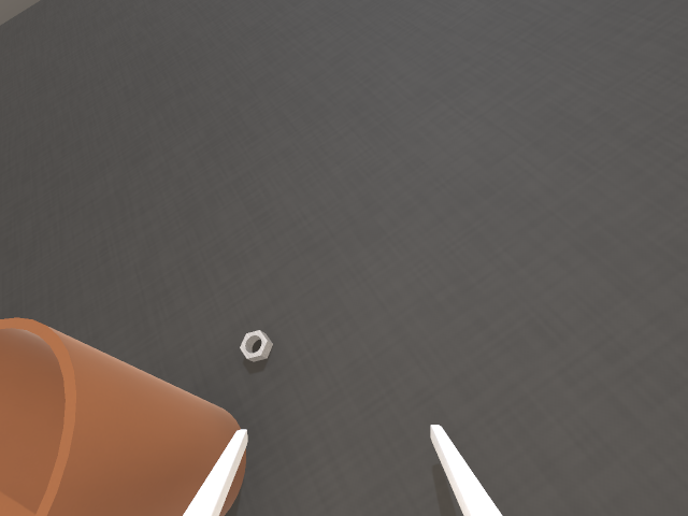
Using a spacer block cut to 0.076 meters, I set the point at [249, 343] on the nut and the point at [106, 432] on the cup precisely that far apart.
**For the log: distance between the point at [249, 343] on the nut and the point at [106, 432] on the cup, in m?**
No need to estimate: it's 0.076 meters.

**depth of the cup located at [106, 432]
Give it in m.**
That's 0.072 meters.

